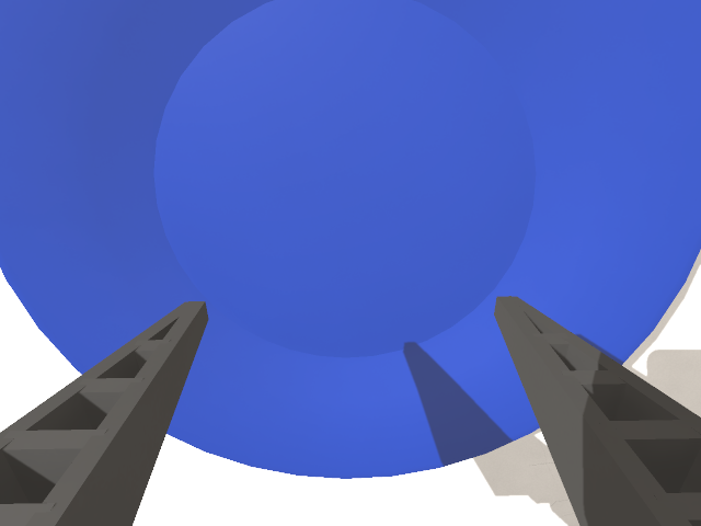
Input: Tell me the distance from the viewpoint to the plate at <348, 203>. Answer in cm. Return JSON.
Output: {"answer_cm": 16.3}
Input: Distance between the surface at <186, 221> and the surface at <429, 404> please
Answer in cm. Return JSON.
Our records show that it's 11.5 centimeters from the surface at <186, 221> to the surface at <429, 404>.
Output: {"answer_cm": 11.5}
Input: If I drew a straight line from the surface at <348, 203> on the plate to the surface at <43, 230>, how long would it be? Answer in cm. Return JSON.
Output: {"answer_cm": 9.8}
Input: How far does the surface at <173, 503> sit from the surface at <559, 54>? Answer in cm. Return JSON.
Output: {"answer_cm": 25.1}
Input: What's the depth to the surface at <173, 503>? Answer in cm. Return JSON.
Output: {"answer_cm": 22.8}
